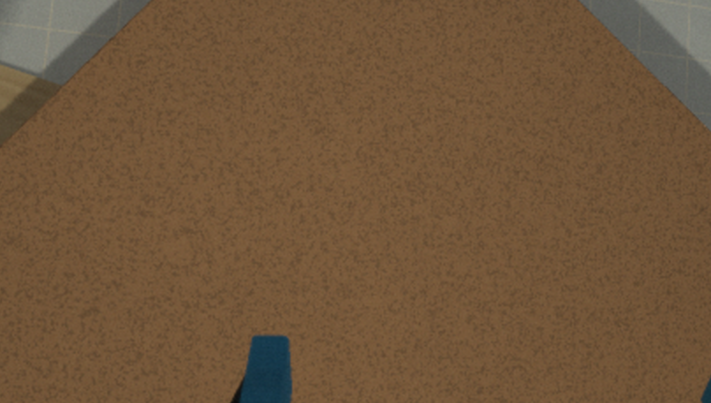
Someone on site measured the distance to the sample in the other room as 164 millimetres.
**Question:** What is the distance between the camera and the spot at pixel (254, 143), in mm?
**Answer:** 231

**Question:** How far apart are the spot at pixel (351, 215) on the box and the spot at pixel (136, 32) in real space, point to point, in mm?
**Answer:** 95

